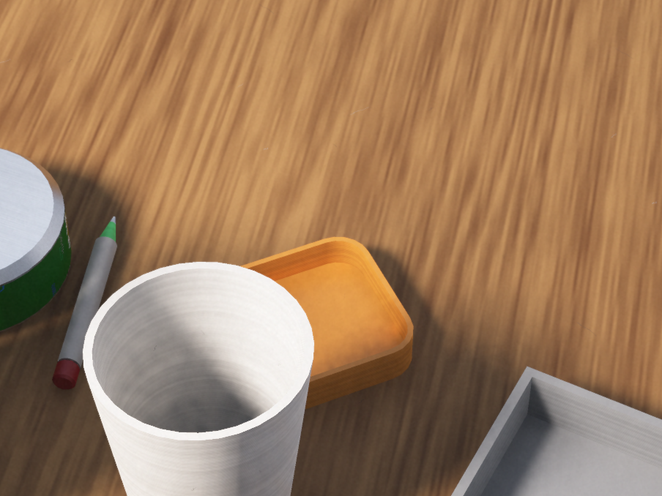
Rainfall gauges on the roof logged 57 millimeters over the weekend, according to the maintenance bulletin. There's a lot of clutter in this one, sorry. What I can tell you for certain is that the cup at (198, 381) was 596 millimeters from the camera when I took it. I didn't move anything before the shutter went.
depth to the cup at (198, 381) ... 596 millimeters
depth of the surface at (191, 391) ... 598 millimeters
